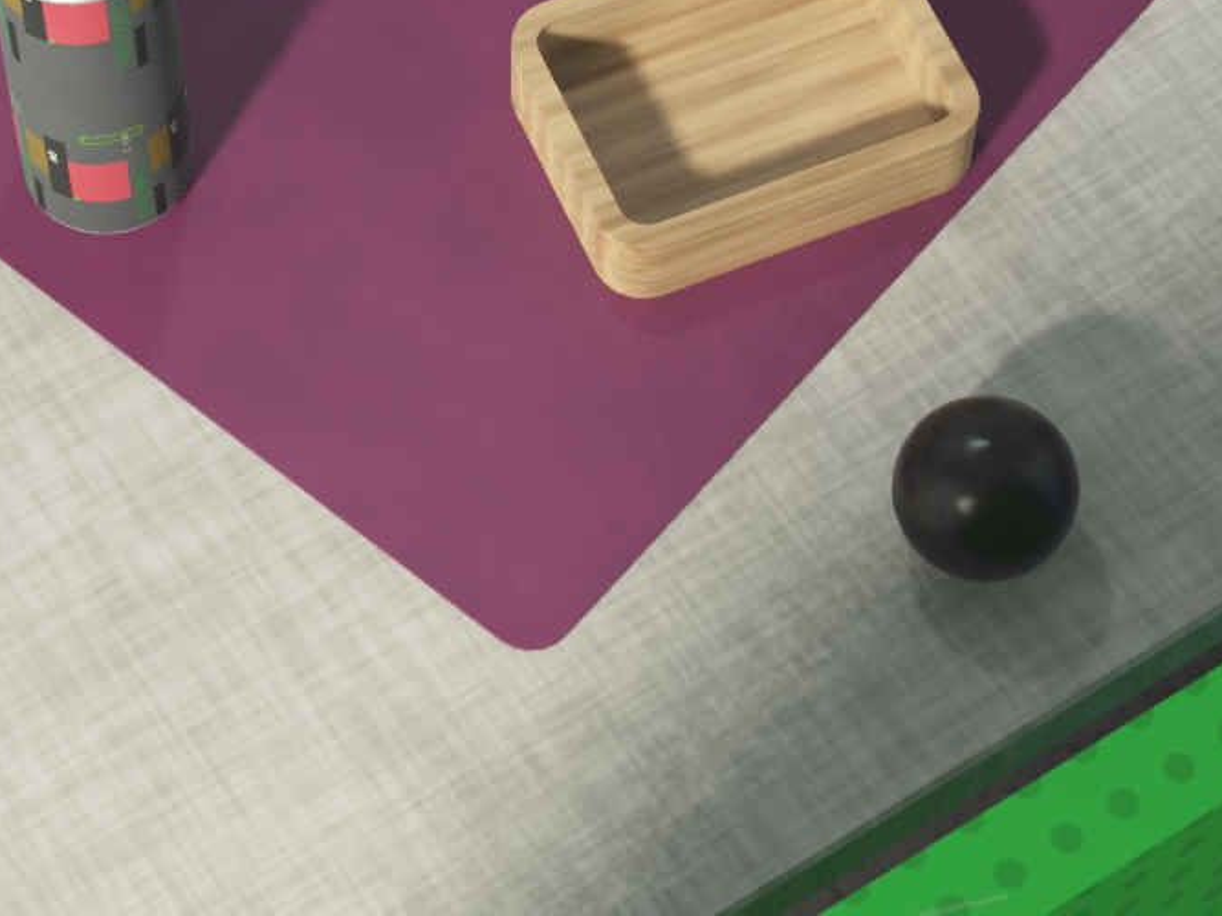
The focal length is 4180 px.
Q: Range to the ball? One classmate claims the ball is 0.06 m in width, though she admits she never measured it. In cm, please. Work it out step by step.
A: Actual size ≈ 5.4 cm
Edge pixels: (918, 422), (1050, 554)
Apparent size = √((1050 - 918)² + (554 - 422)²) = 187 px
Distance = focal length × actual size / apparent size = 4180 × 5.4 / 187 = 120.7 cm
